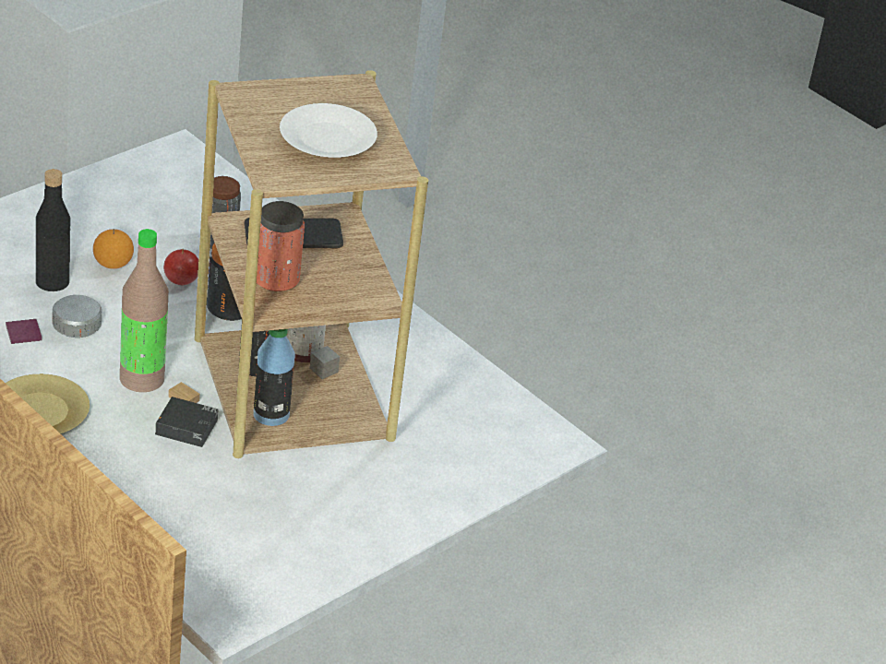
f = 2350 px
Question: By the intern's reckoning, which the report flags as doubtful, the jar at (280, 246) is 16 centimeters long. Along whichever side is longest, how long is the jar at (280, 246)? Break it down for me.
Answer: Distance ≈ 374.4 cm
Endpoints: (277, 291), (284, 201)
Apparent size = √((284 - 277)² + (291 - 201)²) = 90 px
Actual size = distance × apparent size / focal length = 374.4 × 90 / 2350 = 14.3 cm
